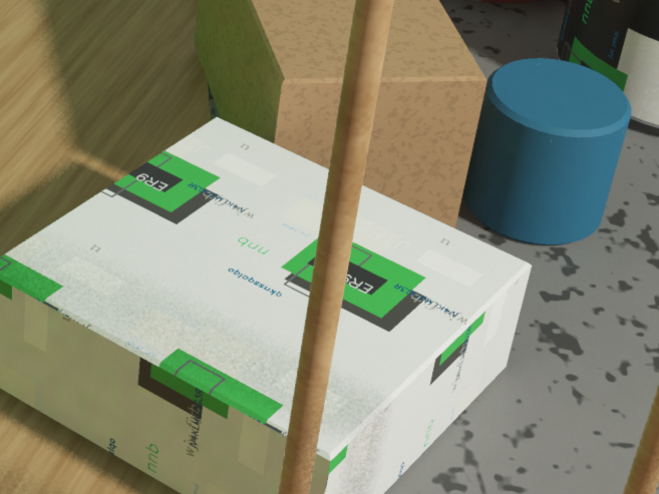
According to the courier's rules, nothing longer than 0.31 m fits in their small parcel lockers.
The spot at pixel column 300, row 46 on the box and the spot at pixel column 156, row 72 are 0.082 m apart.
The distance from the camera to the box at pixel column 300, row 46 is 0.397 m.
